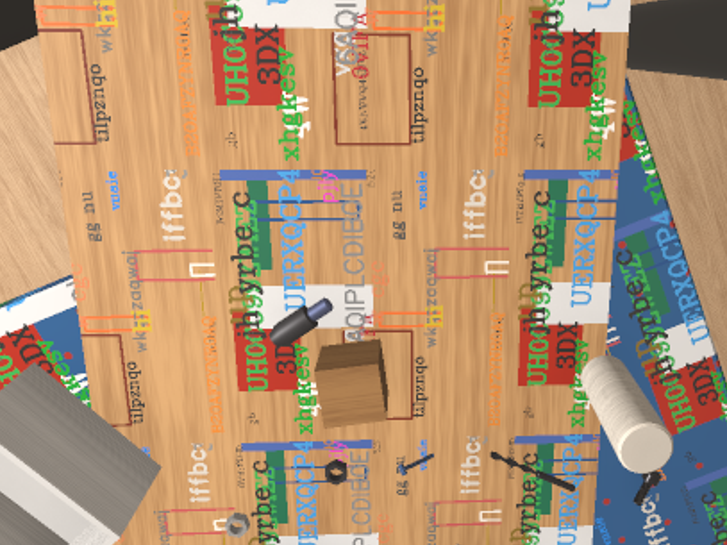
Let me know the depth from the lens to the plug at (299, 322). 42.5 cm.
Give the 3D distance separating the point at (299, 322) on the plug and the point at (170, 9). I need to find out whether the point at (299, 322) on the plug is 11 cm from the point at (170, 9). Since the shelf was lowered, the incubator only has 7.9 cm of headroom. 18.1 cm.
